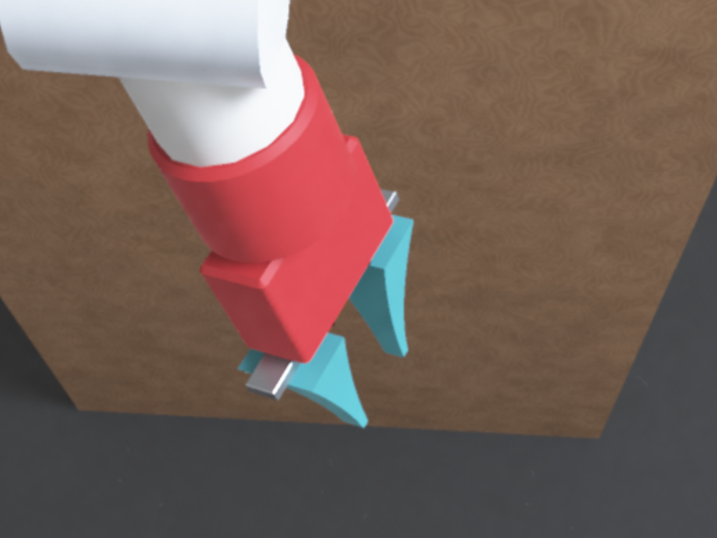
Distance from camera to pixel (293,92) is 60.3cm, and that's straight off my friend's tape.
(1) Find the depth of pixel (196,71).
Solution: 54.7cm
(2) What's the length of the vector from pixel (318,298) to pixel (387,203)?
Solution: 8.5cm
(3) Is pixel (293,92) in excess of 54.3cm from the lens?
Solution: yes
